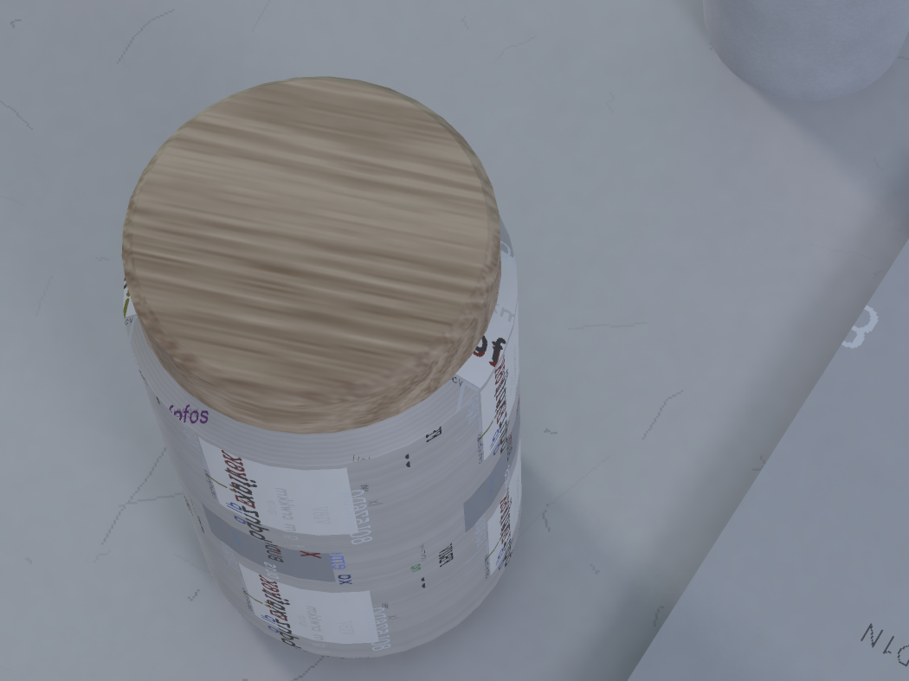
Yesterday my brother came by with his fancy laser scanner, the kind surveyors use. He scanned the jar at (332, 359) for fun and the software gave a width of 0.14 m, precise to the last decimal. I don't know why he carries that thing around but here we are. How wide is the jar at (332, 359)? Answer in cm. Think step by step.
Physical span ≈ 14.0 cm (your figure)
So the width is 14.0 cm.
